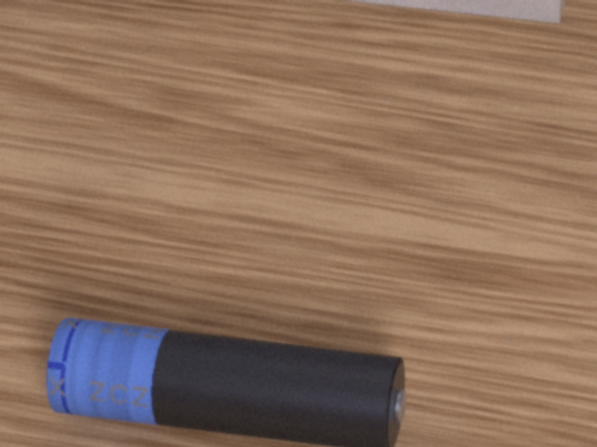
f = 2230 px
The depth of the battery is 41.2 cm.
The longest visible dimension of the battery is 6.7 cm.
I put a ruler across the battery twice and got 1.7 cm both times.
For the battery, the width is 1.7 cm.
